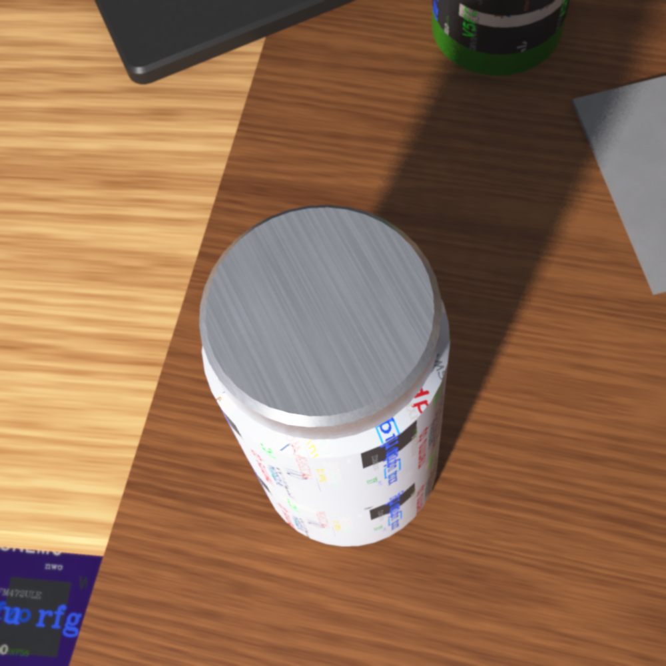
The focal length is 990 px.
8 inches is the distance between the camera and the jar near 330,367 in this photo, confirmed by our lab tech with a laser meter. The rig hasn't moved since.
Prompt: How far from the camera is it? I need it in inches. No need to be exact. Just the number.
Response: 8

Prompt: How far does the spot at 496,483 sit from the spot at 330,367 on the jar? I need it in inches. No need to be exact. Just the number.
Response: 5

